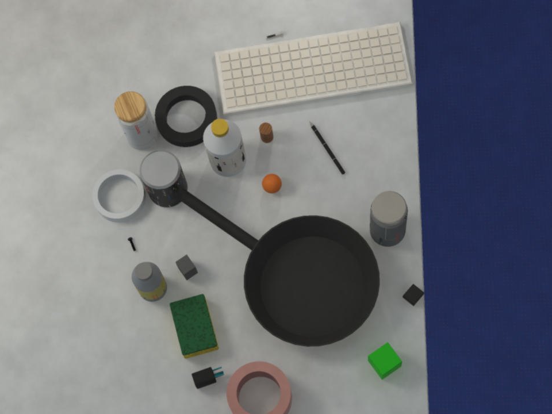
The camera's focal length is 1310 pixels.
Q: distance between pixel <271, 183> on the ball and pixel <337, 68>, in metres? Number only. 0.26
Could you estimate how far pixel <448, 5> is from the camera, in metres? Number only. 3.49
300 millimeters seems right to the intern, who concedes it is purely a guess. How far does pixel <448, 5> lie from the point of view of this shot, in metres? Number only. 3.49
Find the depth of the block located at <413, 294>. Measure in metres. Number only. 2.33
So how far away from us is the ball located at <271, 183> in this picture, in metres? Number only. 2.39
